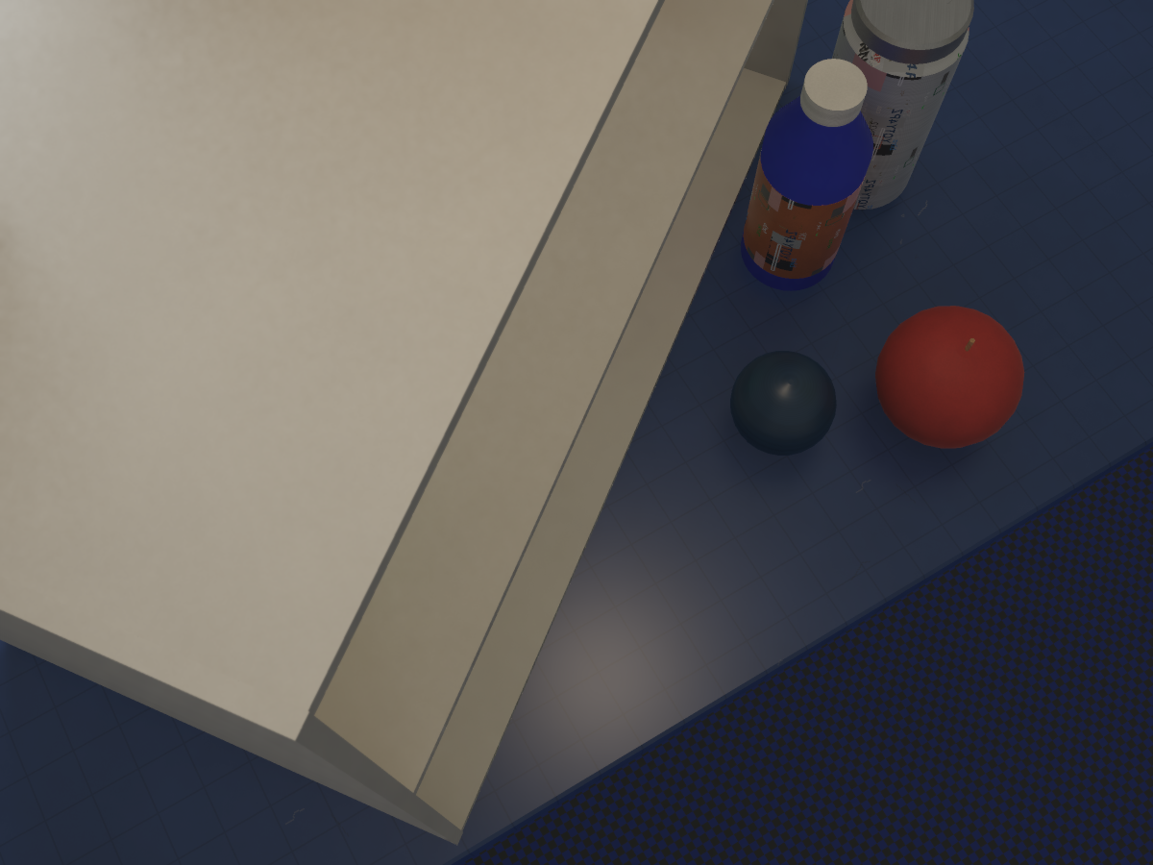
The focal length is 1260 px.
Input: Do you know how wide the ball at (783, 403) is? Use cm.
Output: 5.5 centimetres
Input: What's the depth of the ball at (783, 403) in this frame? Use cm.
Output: 65.5 centimetres
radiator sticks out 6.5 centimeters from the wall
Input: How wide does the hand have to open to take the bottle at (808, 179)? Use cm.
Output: 5.4 centimetres
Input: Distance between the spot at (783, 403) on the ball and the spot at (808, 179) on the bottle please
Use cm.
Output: 11.4 centimetres
